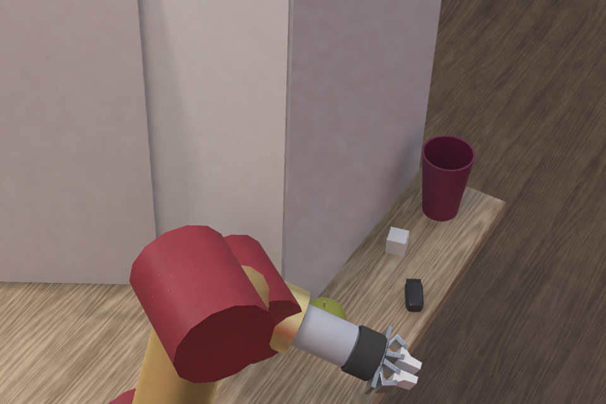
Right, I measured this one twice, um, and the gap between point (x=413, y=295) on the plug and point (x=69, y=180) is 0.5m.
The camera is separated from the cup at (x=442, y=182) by 1.78m.
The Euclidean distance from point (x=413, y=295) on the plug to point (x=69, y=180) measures 0.5m.
